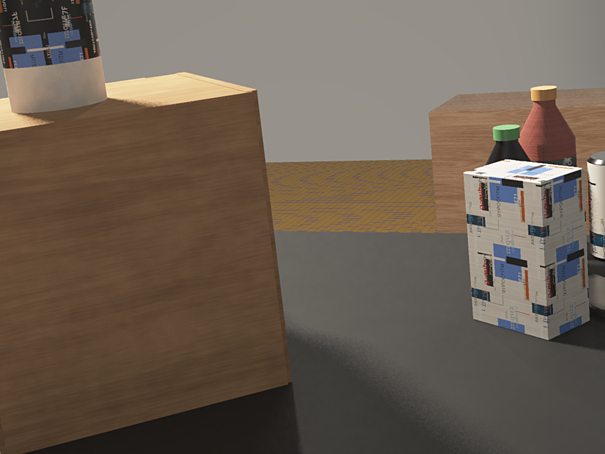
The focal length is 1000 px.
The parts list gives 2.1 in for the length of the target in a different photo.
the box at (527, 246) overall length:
6.8 in
